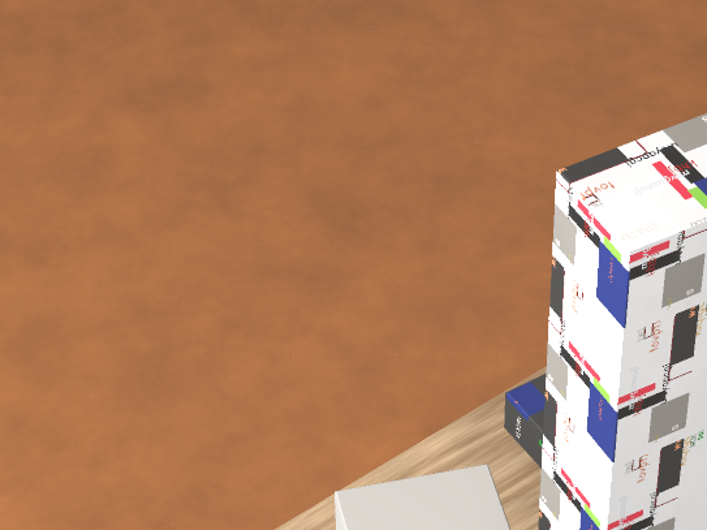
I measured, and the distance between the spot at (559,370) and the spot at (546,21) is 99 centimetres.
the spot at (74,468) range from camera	165.9 centimetres
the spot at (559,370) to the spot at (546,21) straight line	99 centimetres
